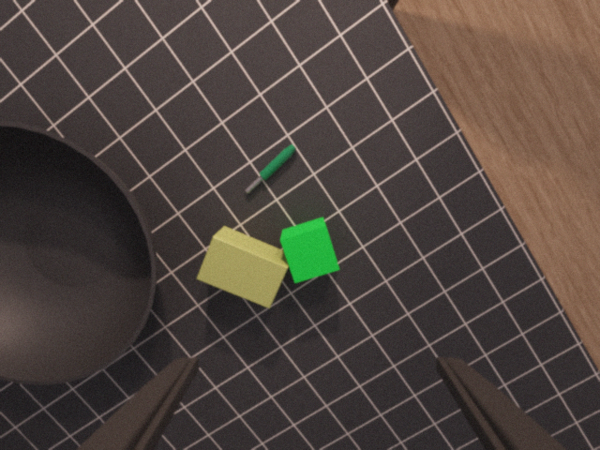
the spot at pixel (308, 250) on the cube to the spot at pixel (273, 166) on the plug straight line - 2.9 in
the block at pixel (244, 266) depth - 9.9 in
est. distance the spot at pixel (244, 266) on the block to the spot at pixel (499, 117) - 41.8 in
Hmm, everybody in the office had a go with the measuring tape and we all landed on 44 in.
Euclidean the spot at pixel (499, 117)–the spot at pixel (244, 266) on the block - 44 in
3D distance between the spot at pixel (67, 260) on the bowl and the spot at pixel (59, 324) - 2.2 in
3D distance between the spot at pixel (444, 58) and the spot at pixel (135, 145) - 41.4 in
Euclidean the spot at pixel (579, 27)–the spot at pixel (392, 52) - 46 in
